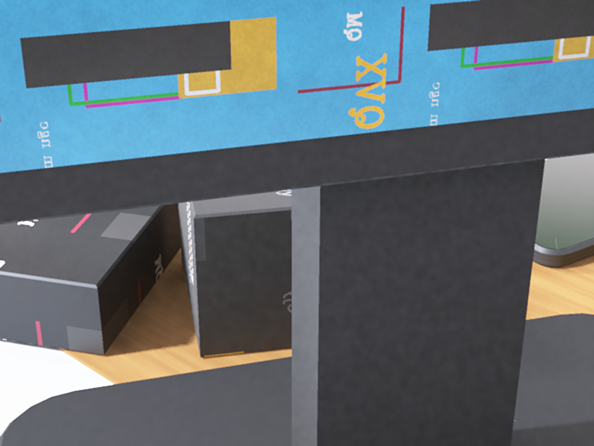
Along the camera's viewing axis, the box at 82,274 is 37 cm out.
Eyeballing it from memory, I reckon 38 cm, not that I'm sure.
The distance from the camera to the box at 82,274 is 37 cm.
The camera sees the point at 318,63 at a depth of 22 cm.
